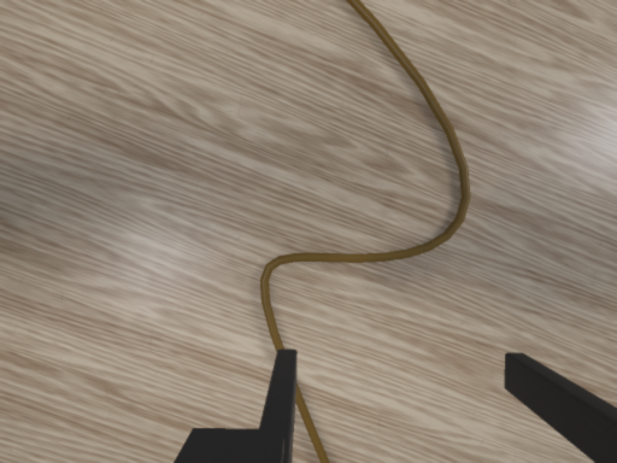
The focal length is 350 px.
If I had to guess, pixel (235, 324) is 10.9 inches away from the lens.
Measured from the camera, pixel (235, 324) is 9.4 inches away.
